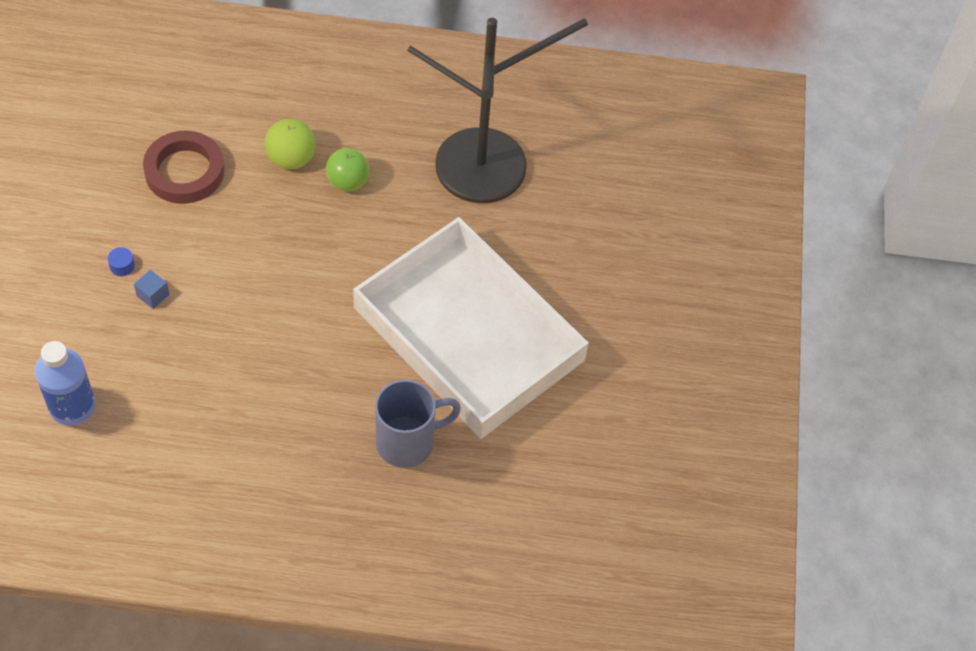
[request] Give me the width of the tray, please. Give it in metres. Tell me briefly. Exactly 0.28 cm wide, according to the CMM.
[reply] 0.28 cm can't be right. It looks like about 0.28 m.
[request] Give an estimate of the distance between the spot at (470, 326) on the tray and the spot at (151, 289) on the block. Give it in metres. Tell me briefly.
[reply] The distance is about 0.43 m.
